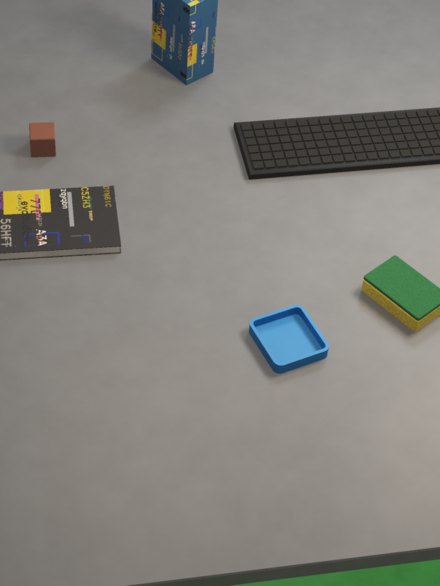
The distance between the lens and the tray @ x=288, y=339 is 1.73m.
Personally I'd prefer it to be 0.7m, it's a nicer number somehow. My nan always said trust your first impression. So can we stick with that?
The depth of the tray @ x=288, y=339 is 1.73m.
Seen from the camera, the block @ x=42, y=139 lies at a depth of 1.94m.
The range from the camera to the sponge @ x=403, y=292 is 1.77m.
